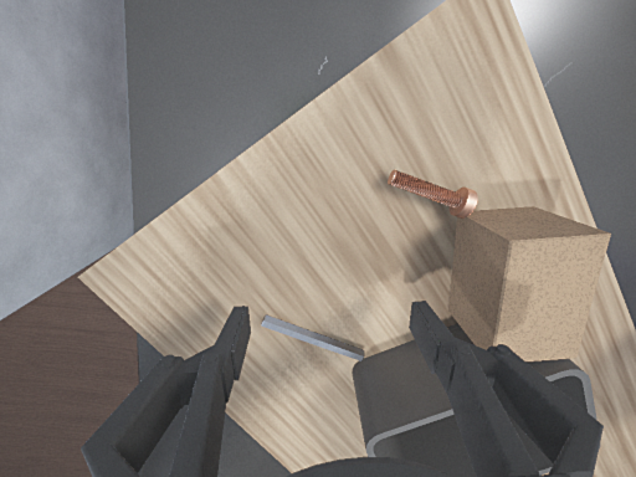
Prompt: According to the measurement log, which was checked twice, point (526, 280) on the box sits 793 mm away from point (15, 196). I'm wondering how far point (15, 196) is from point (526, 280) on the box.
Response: The Euclidean distance from point (526, 280) on the box to point (15, 196) measures 793 mm.

